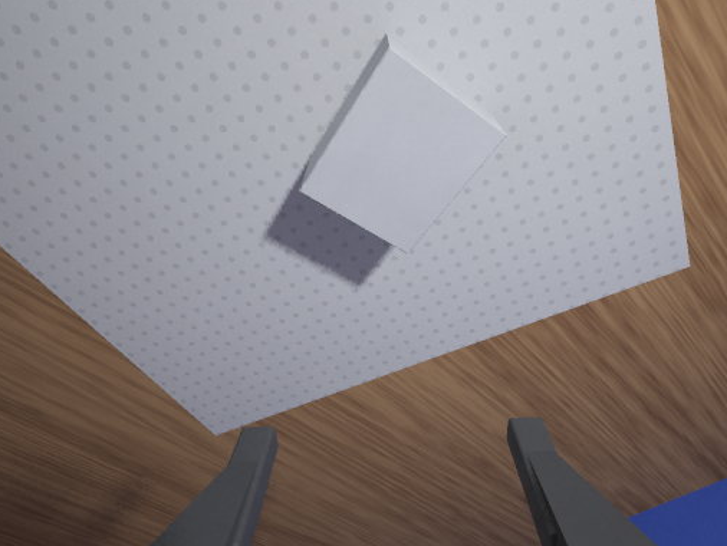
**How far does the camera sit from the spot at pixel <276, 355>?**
38.1 cm

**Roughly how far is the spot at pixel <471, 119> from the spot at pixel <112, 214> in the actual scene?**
24.5 cm

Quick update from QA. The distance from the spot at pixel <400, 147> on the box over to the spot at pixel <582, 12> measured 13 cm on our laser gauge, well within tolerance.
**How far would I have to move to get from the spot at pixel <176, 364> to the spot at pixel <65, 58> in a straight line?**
24.5 cm

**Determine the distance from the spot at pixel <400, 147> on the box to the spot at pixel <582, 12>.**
13 cm

